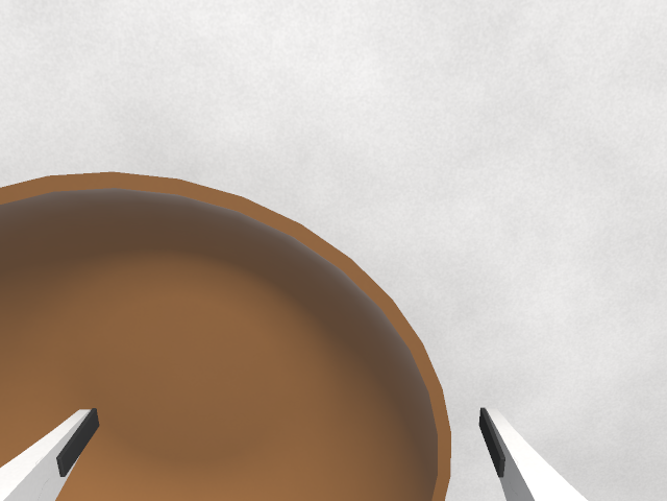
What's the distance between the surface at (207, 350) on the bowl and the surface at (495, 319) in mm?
80 mm

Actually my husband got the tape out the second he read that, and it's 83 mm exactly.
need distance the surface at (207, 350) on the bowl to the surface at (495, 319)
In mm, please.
83 mm

